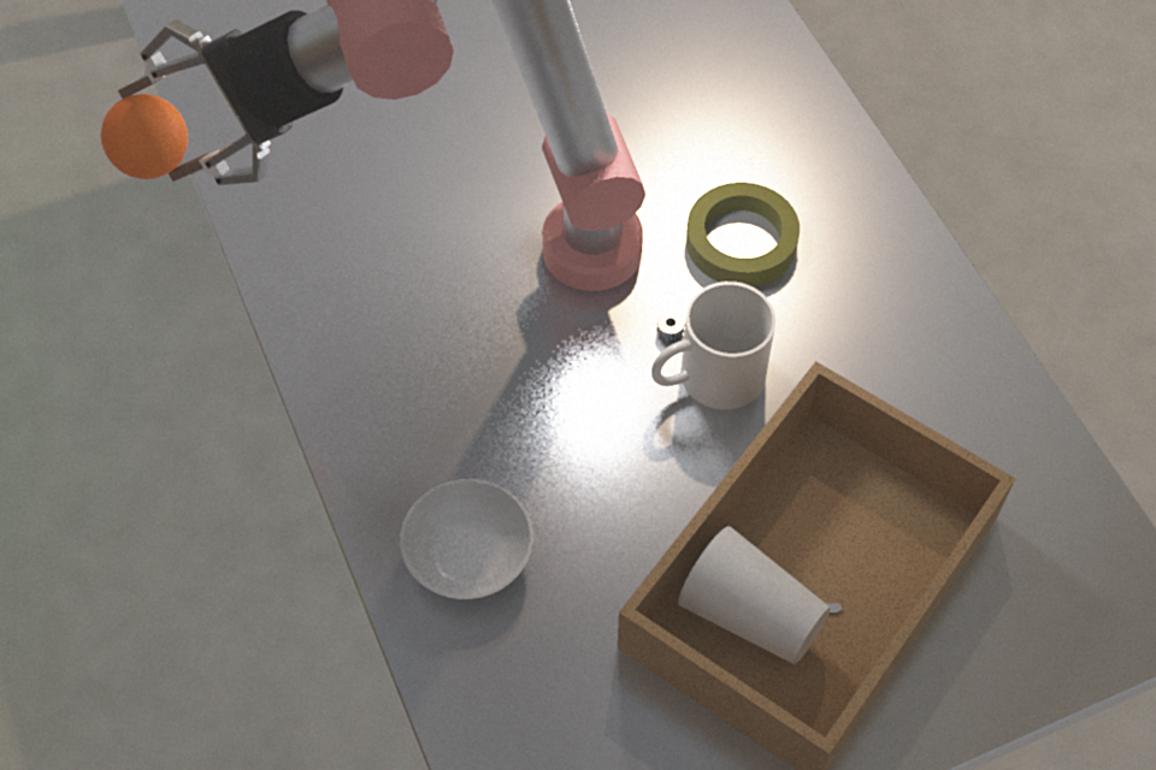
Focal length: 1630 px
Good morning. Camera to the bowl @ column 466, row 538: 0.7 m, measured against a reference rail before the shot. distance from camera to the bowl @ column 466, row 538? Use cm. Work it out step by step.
Distance ≈ 70.0 cm (given)
Answer: 70.0 cm
